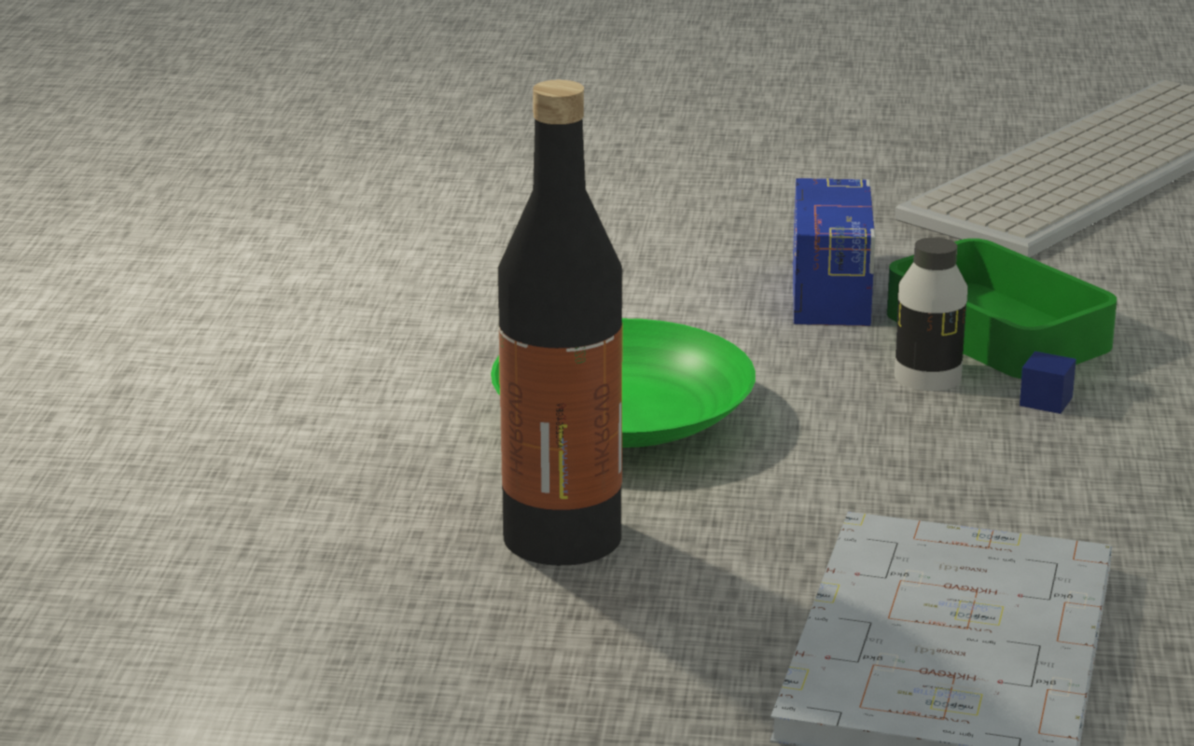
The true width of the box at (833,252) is 0.06 m.
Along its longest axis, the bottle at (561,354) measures 0.31 m.
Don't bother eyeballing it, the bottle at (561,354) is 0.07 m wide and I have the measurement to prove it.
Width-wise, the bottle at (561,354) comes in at 0.07 m.
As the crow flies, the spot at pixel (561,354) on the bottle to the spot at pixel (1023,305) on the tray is 0.52 m.
